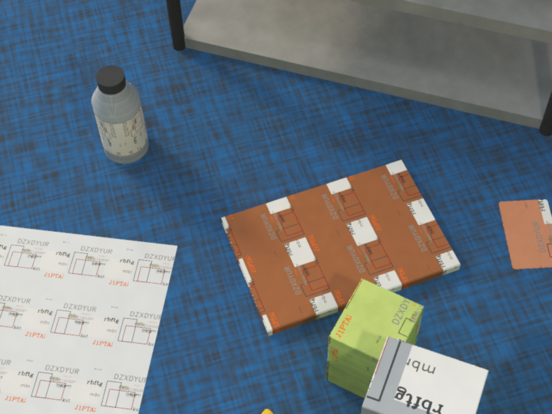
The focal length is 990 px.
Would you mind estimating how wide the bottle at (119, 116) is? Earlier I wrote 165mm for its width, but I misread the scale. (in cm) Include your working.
Distance ≈ 107.1 cm
Edges: (95, 120), (141, 108)
Span in the image = √((141 − 95)² + (120 − 108)²) = 48 px
Actual span = distance × span in the image ÷ focal length = 107.1 × 48 ÷ 990 = 5.2 cm
